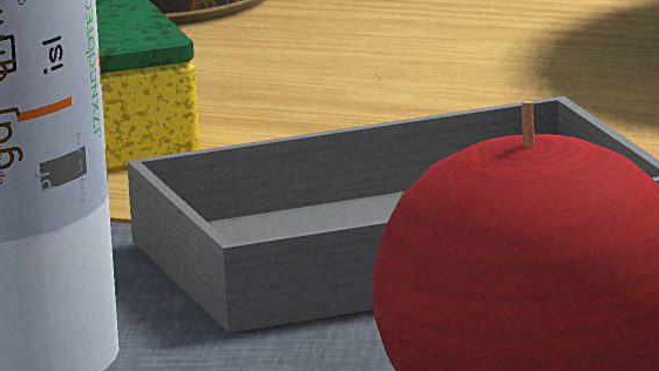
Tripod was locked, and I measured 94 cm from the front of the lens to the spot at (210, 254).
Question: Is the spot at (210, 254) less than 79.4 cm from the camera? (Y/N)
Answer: N.

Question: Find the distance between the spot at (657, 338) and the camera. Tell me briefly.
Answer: 85 cm from the camera.

